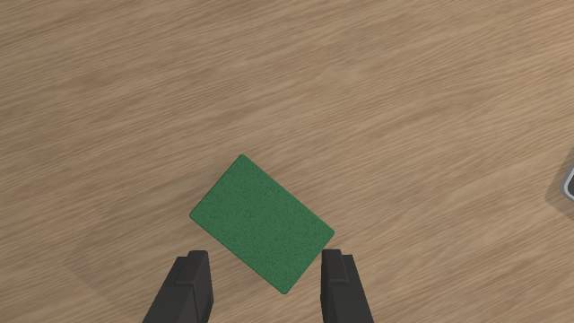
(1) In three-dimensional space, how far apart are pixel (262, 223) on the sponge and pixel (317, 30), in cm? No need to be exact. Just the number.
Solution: 19
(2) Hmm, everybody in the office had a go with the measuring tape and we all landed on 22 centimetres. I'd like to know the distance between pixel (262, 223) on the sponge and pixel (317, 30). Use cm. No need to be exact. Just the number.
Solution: 22
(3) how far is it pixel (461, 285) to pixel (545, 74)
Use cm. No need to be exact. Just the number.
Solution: 27
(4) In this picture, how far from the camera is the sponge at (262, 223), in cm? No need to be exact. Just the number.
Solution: 28
